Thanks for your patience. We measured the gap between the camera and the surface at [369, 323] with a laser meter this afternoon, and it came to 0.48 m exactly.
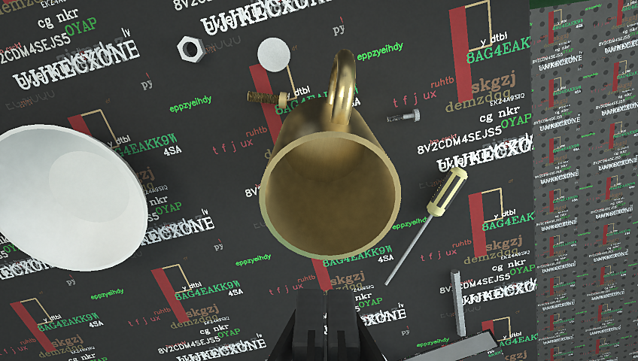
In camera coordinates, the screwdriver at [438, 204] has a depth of 0.39 m.
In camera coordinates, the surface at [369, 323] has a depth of 0.48 m.
